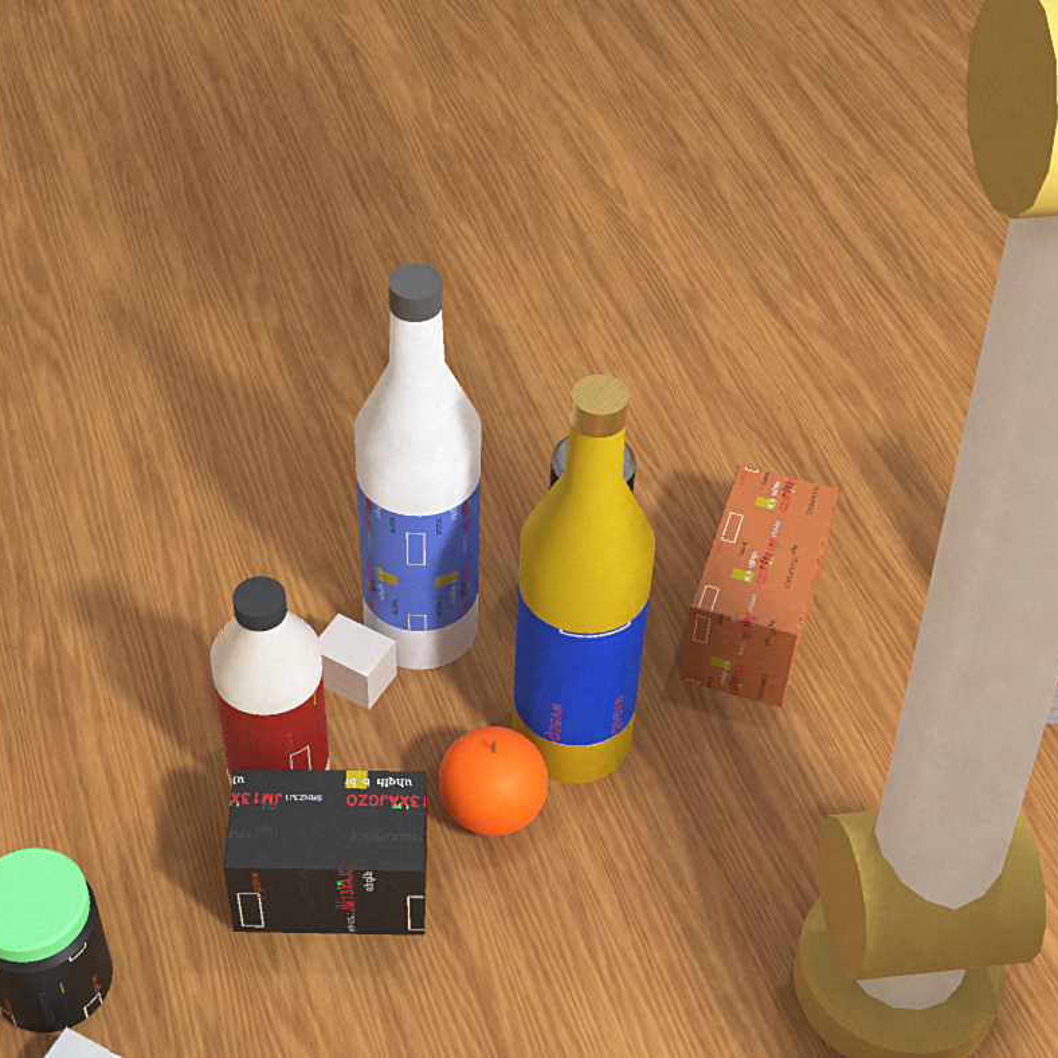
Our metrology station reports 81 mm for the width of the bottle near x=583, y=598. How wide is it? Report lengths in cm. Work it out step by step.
Actual span ≈ 8.1 cm (your figure)
So the width is 8.1 cm.
